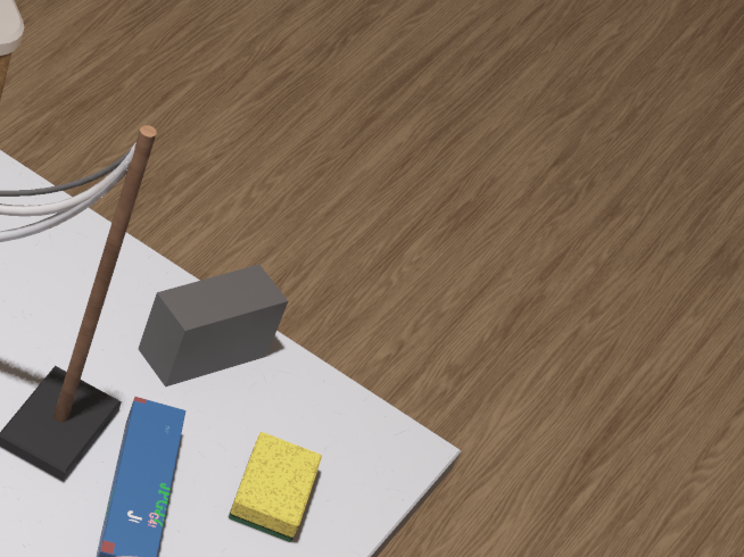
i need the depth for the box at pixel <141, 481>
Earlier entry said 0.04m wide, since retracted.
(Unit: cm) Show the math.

Actual size ≈ 4.9 cm
Endpoints: (112, 480), (168, 492)
Apparent size = √((168 − 112)² + (492 − 480)²) = 57 px
Focal length ≈ 2260 px
Distance = focal length × actual size / apparent size = 2260 × 4.9 / 57 = 194.3 cm
